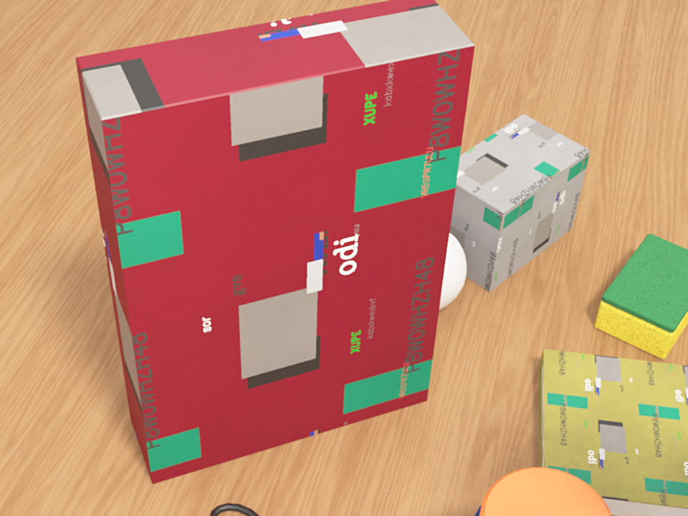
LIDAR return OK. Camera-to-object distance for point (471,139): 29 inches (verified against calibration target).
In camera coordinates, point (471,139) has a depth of 29 inches.
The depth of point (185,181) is 16 inches.
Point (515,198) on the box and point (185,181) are 9 inches apart.
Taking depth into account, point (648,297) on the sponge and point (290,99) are 11 inches apart.
